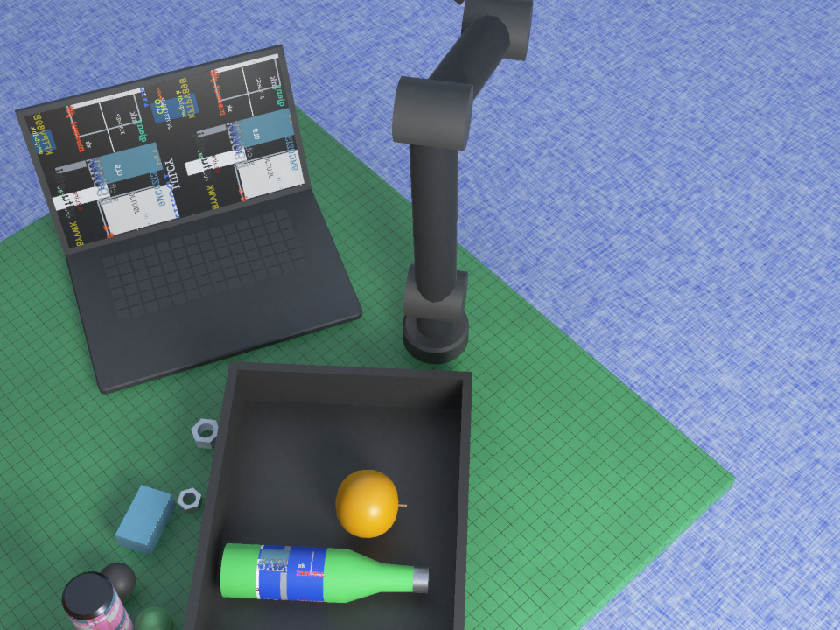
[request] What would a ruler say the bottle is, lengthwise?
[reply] 0.23 meters.
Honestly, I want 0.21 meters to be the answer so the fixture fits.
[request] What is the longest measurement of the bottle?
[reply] 0.23 meters.
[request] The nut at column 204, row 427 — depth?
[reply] 1.5 meters.
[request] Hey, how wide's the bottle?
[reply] 0.06 meters.
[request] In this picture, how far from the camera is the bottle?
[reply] 1.33 meters.
